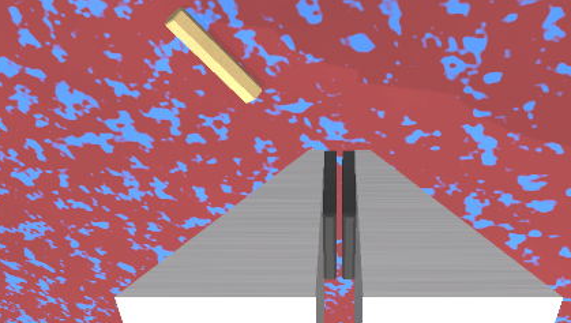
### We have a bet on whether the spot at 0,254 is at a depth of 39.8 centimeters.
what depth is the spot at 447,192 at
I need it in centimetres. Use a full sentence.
Seen from the camera, the spot at 447,192 lies at a depth of 21.7 cm.

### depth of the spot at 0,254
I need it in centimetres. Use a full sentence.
The depth at the spot at 0,254 is 33.1 cm.

